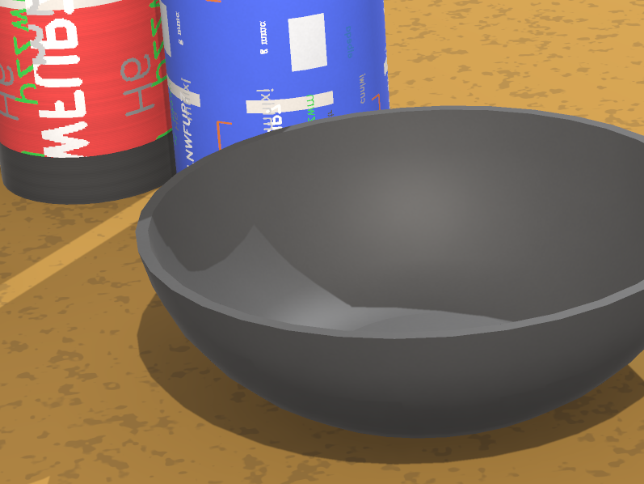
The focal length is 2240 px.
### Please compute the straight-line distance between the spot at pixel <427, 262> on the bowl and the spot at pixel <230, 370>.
roughly 3.8 inches

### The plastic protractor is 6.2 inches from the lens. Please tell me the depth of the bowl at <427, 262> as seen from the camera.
roughly 23 inches

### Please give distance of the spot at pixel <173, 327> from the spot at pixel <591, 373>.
roughly 5.2 inches

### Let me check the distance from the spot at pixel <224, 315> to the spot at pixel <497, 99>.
roughly 10 inches

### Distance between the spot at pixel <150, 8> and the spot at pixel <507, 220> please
roughly 5.3 inches

